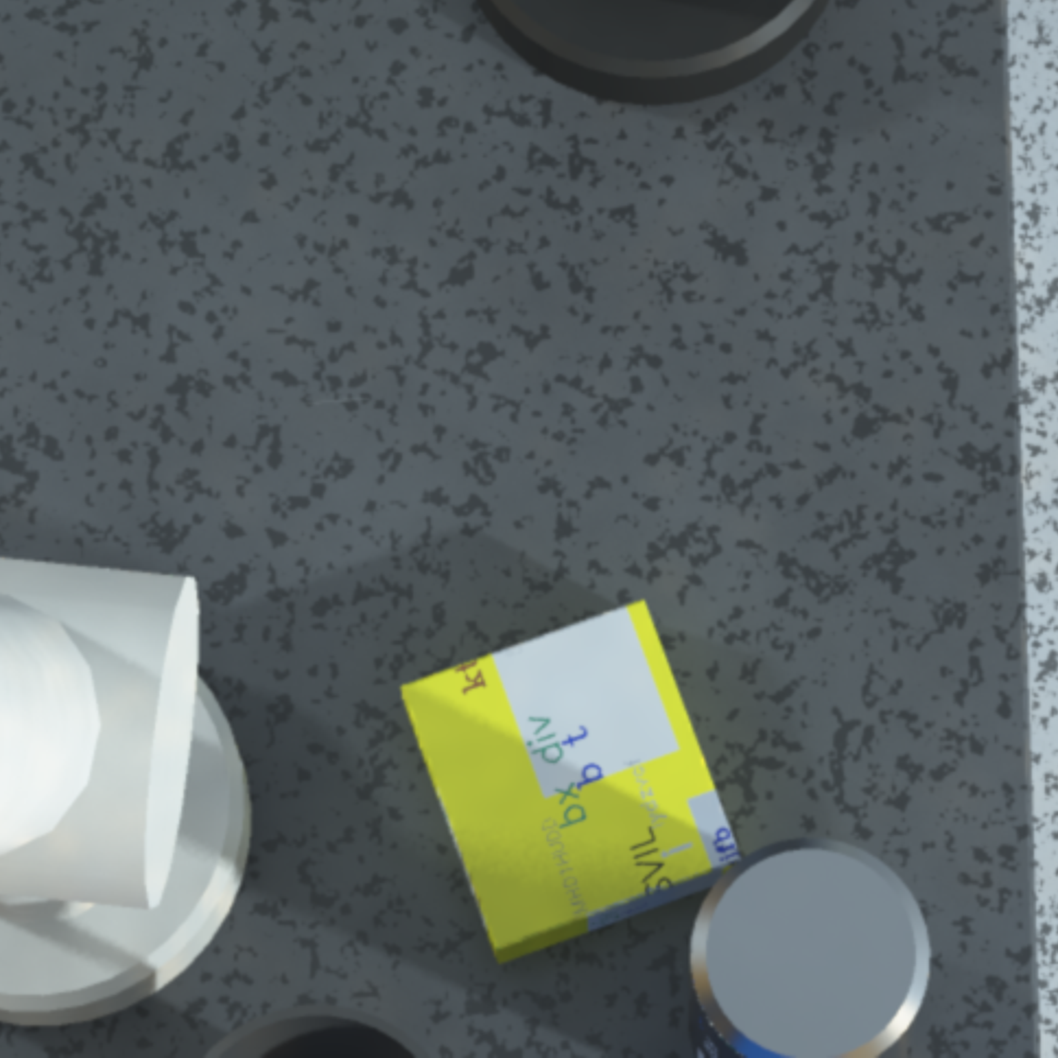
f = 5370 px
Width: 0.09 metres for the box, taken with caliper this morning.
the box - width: 0.09 metres
